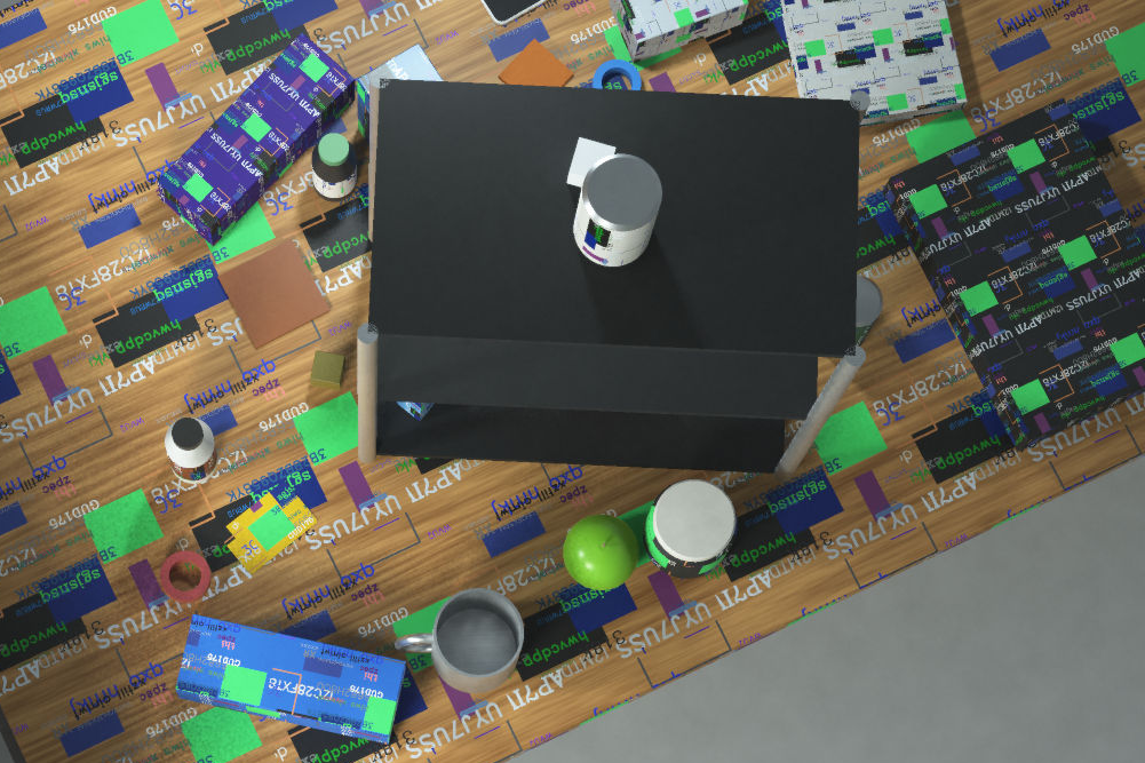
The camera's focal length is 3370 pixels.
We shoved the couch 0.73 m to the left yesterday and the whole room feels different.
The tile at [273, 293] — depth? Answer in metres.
3.4

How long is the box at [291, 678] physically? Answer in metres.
0.21

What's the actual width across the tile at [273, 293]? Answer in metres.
0.08

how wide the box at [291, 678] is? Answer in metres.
0.08

